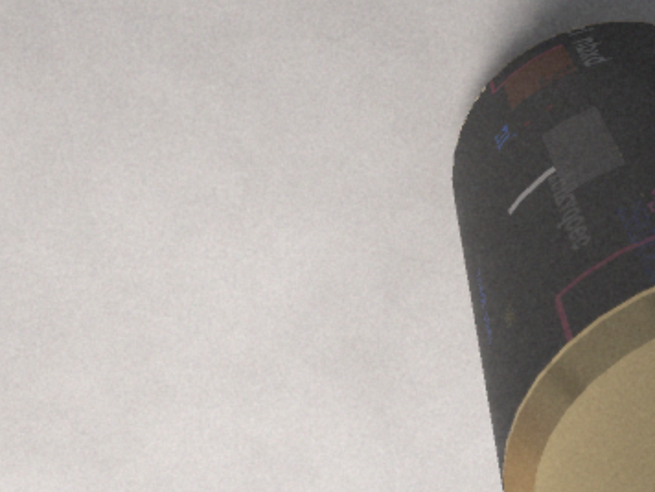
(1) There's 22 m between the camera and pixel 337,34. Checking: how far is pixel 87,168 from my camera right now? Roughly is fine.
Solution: 24cm
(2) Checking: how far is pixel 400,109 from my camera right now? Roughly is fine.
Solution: 23cm
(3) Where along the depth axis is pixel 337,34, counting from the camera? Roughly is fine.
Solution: That 22 m doesn't fit this picture. I'd estimate 22cm.
